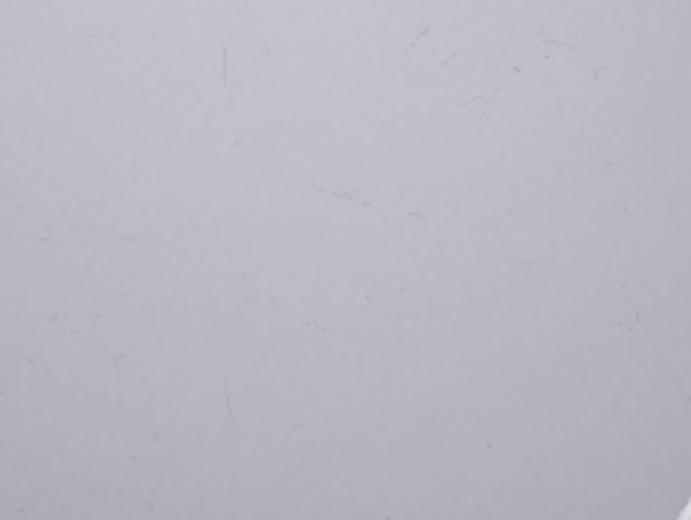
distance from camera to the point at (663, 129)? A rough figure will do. 0.2 metres
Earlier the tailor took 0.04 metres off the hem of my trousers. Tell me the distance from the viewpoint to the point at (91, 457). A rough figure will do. 0.21 metres
